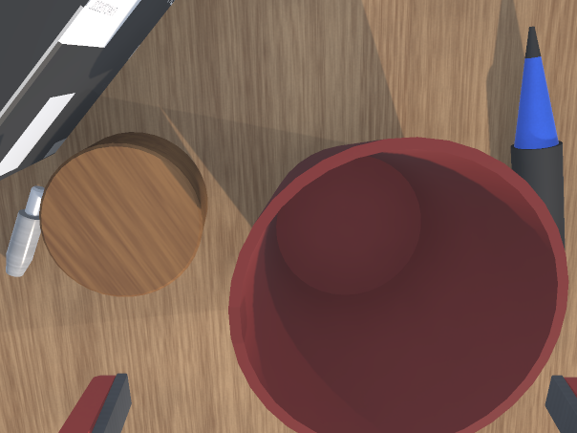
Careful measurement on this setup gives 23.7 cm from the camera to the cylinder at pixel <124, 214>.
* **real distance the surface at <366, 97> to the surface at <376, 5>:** 4.2 cm
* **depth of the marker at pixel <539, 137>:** 26.2 cm
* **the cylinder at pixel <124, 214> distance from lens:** 23.7 cm
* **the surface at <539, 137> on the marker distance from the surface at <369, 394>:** 14.1 cm
